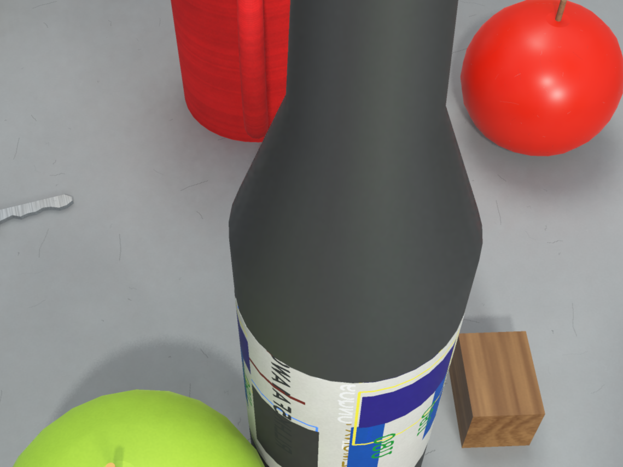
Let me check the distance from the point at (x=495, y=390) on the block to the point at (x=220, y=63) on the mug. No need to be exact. 7 inches.
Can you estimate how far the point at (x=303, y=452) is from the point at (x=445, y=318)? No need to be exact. 3 inches.
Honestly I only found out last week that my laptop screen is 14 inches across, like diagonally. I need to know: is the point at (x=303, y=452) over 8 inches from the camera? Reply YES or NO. YES.
